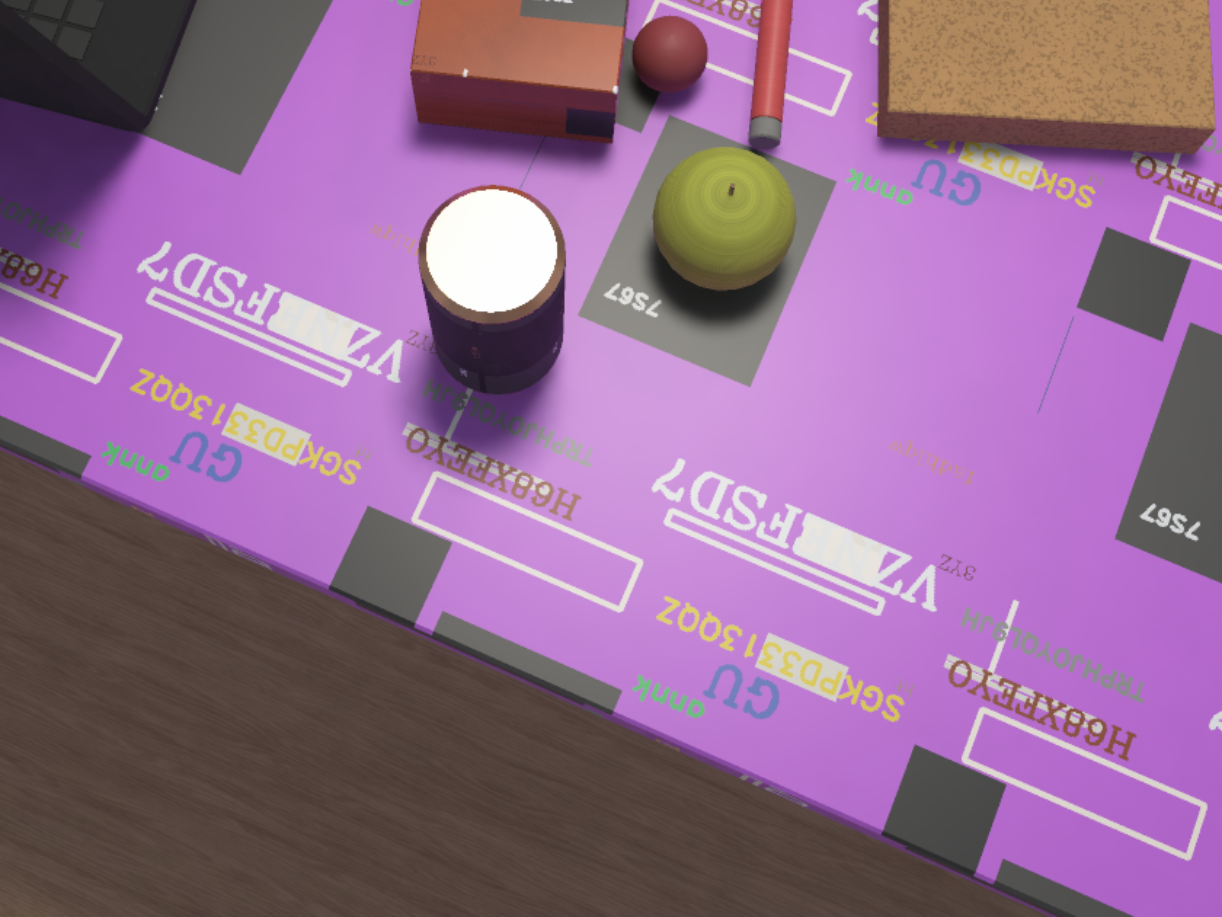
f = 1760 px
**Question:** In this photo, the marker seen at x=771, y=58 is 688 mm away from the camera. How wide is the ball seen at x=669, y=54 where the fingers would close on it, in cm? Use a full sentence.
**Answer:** The ball seen at x=669, y=54 measures 2.9cm across.

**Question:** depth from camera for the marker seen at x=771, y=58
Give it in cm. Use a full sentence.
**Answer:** In camera coordinates, the marker seen at x=771, y=58 has a depth of 68.8cm.

